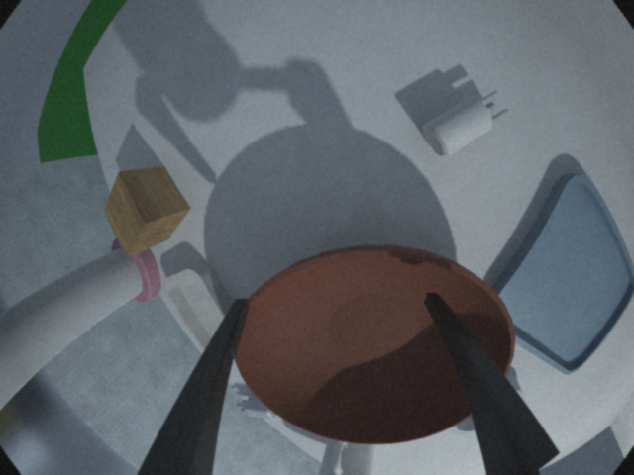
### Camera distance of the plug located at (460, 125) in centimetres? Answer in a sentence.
It's roughly 10.1 cm from the lens.

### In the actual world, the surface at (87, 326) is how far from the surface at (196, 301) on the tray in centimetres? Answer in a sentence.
I'd say 12.8 cm.

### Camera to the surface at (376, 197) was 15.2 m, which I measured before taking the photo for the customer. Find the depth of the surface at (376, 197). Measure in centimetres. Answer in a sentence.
That 15.2 m doesn't fit this picture. I'd estimate 15.2 cm.

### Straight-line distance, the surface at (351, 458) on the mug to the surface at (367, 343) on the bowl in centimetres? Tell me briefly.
Straight line: 19.8 cm.

